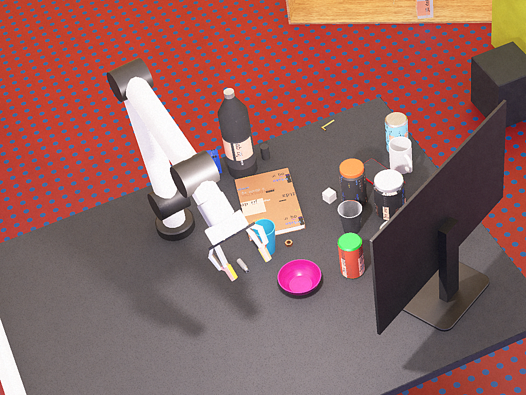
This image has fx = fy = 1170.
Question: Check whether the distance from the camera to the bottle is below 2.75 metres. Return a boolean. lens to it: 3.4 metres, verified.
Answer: false

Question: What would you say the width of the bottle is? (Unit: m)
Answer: 0.09 metres wide.

